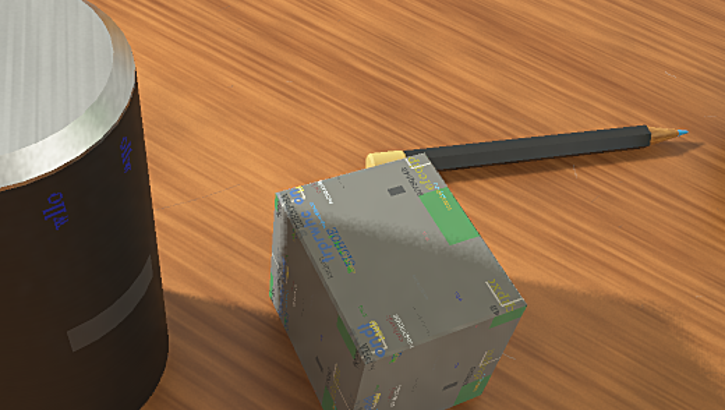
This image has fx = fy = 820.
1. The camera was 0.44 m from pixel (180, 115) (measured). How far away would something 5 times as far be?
2.2 m.
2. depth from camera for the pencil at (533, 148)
0.44 m.
